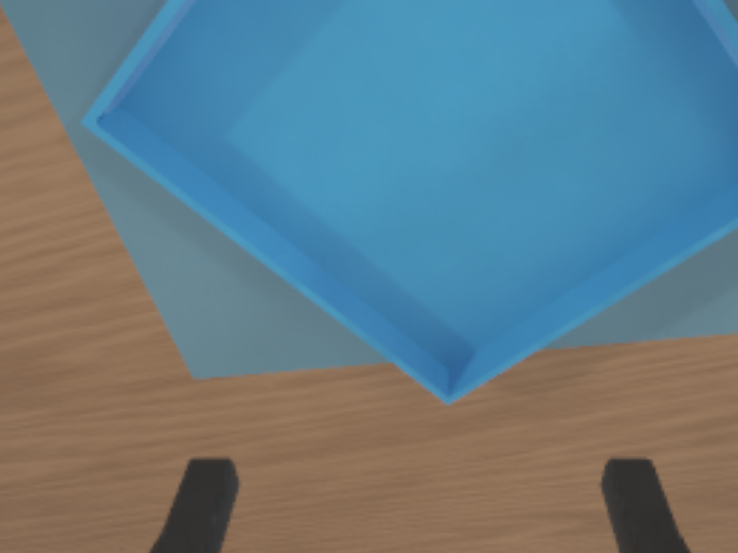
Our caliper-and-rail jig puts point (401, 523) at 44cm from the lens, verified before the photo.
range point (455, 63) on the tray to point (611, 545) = 37.2cm
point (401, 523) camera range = 44cm
